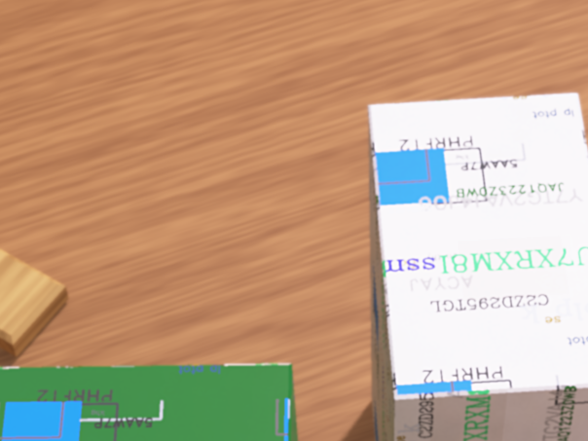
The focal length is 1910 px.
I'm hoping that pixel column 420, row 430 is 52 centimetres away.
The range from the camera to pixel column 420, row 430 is 49 centimetres.
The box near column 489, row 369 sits 48 centimetres from the camera.
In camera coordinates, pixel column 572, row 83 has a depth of 75 centimetres.
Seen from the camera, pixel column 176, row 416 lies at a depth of 45 centimetres.
